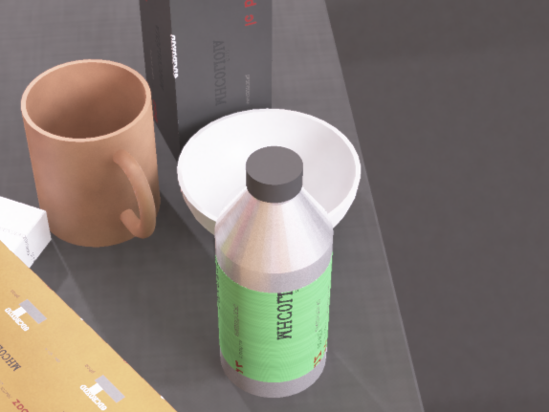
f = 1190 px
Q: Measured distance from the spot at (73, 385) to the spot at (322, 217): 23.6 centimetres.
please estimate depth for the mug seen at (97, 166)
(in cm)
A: 74.5
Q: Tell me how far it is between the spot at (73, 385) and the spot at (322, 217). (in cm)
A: 23.6
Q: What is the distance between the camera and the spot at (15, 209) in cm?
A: 77.9
